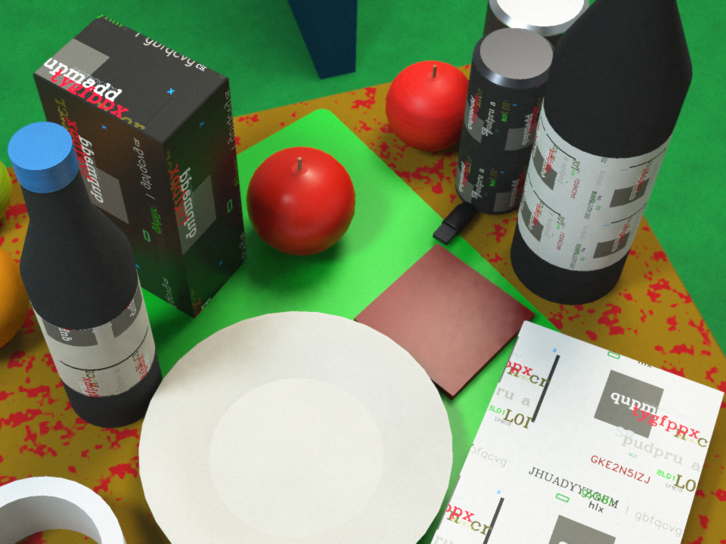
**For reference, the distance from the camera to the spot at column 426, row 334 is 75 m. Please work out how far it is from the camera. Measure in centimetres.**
I think there's been a mix-up: it looks like 74.7 centimeters, not 75 m.

